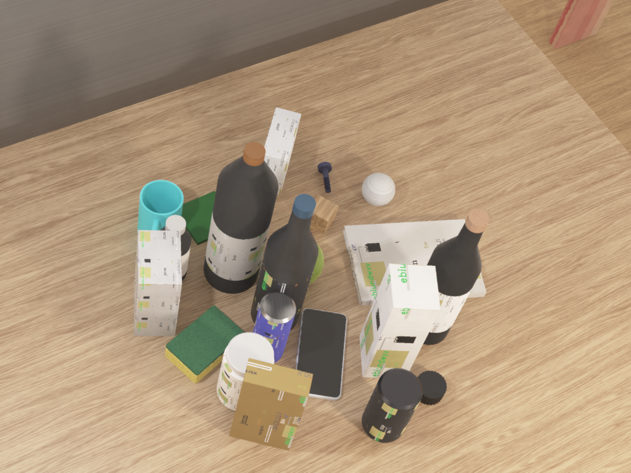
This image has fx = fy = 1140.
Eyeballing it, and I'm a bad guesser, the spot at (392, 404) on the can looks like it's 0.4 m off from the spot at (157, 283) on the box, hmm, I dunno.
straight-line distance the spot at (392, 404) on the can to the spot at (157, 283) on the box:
0.37 m.
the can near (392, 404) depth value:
1.6 m.
